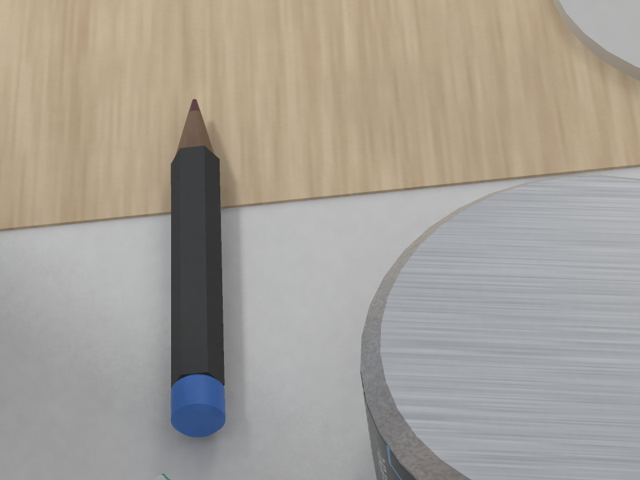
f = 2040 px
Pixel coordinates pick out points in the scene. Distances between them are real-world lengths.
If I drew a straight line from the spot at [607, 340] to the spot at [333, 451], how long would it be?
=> 6.4 cm
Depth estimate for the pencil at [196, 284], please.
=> 42 cm
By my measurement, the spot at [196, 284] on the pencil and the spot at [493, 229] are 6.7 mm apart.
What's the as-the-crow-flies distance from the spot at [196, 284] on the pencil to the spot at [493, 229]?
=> It looks closer to 6.7 cm, so I'd double-check that 6.7 mm.
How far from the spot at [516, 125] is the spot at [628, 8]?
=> 4.2 cm
